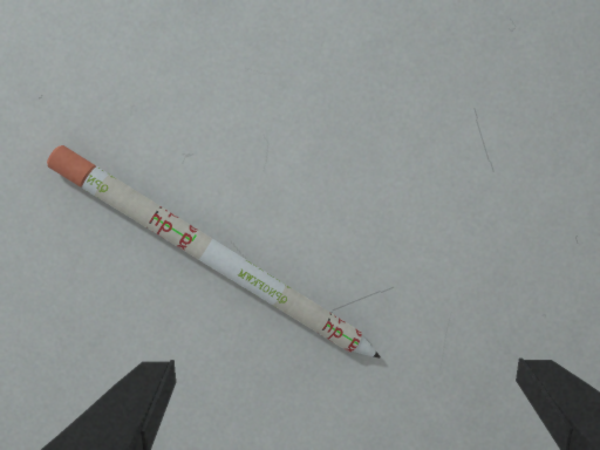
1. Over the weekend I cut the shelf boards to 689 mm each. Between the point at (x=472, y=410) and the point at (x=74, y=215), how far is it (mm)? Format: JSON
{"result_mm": 187}
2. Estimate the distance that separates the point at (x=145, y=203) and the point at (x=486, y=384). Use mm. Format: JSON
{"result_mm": 165}
